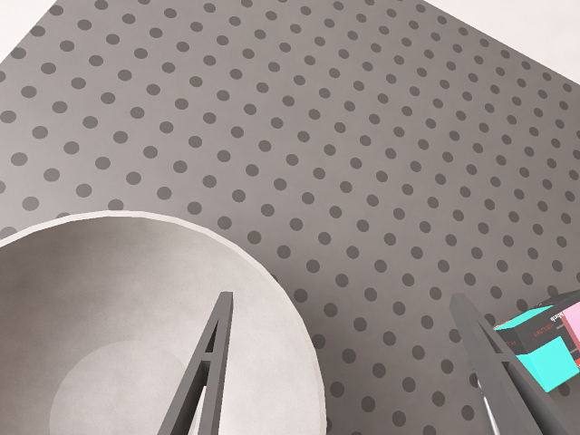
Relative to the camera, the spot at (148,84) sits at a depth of 329 mm.
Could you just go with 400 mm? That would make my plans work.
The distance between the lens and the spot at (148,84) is 329 mm.
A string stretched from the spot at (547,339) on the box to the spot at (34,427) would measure 307 mm.
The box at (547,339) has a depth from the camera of 303 mm.
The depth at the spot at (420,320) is 318 mm.
